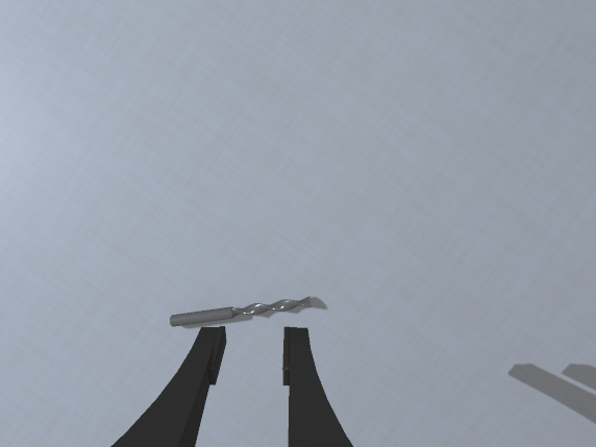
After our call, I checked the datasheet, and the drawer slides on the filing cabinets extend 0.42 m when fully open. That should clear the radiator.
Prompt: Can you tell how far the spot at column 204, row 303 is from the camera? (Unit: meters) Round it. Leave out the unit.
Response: 0.16

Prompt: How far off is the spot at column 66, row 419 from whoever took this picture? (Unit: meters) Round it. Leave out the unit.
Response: 0.16

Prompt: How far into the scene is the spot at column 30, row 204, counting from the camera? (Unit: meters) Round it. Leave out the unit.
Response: 0.16

